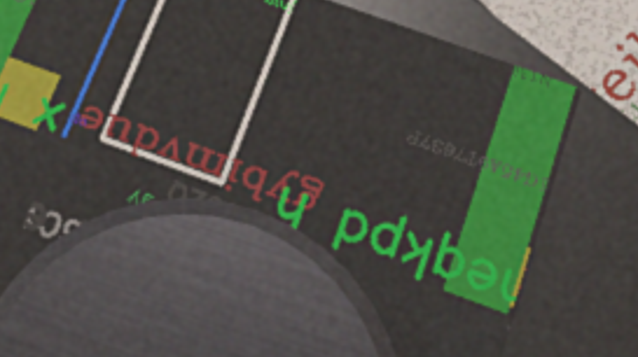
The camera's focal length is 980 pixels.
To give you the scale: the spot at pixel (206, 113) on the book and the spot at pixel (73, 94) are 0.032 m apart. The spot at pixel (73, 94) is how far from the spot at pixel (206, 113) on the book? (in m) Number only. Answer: 0.032
